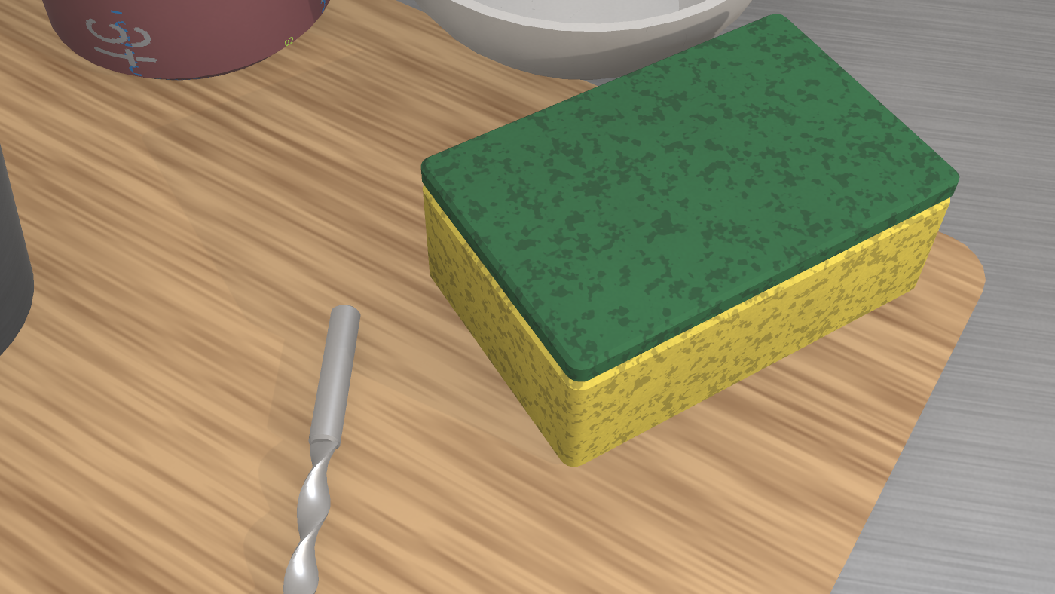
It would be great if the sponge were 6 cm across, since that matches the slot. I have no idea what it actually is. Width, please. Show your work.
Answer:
Depth ≈ 27.9 cm
Opposite edges: (616, 78), (768, 365)
Apparent size = √((768 - 616)² + (365 - 78)²) = 325 px
Focal length ≈ 1250 px
Real size = depth × apparent size / focal length = 27.9 × 325 / 1250 = 7.3 cm
